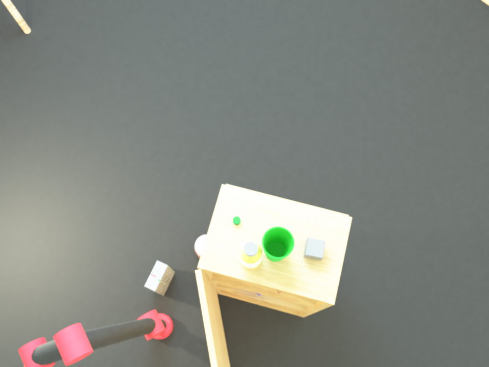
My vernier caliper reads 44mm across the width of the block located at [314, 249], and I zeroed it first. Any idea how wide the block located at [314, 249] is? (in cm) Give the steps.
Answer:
Physical size ≈ 4.4 cm (given)
So the width is 4.4 cm.
